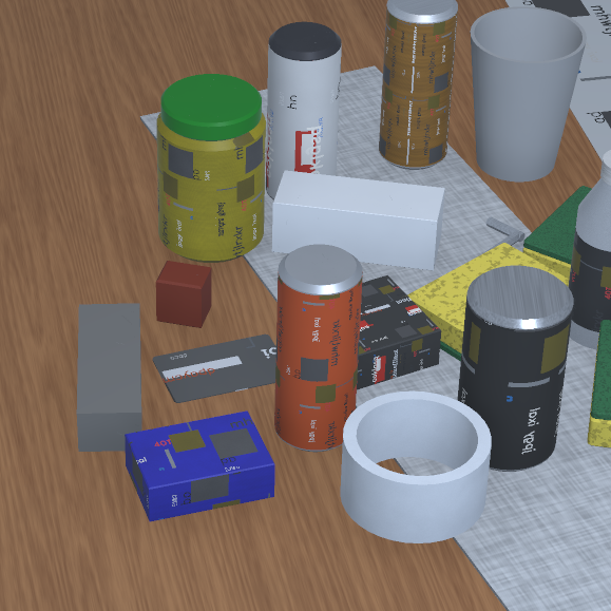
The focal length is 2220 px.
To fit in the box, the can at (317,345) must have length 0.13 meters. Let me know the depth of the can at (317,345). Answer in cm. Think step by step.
Actual size ≈ 13.9 cm
Opposite edges: (315, 451), (321, 245)
Apparent size = √((321 − 315)² + (451 − 245)²) = 206 px
Distance = focal length × actual size / apparent size = 2220 × 13.9 / 206 = 149.8 cm
